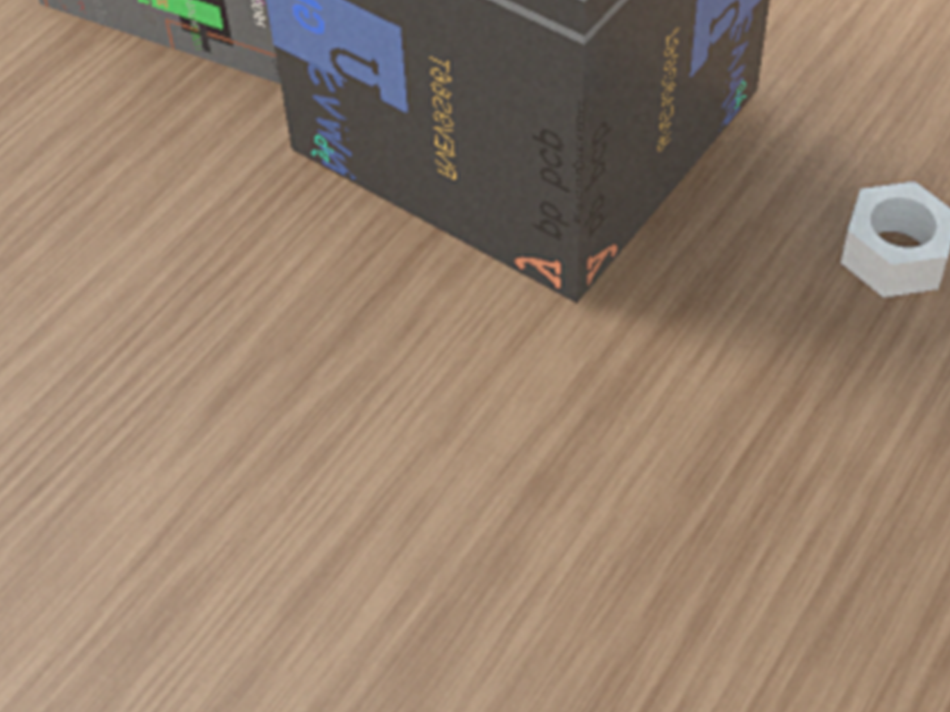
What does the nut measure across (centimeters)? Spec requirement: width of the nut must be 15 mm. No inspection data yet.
around 1.9 cm

